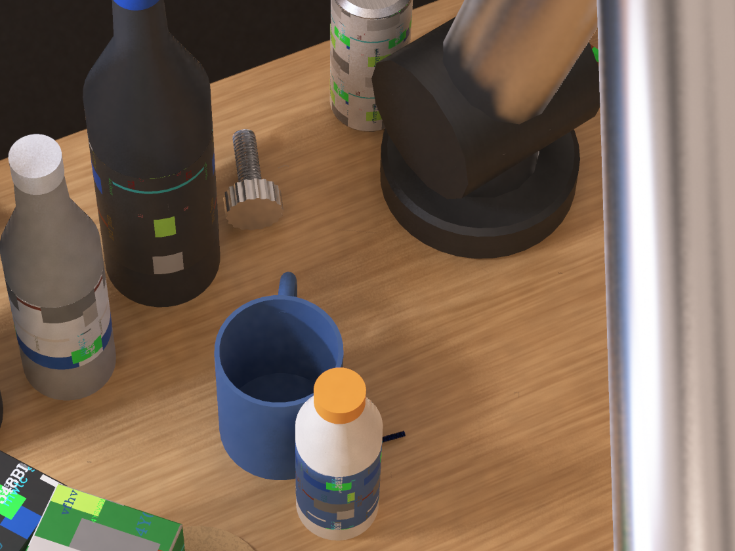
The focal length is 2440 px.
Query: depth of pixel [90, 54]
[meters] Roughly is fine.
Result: Approx. 2.1m
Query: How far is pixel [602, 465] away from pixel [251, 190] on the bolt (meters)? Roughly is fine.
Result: Approx. 0.3m
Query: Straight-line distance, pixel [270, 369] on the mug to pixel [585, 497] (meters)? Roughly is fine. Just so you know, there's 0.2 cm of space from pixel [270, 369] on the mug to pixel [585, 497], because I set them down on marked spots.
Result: Roughly 0.2m. The 0.2 cm figure must have the wrong number or unit.
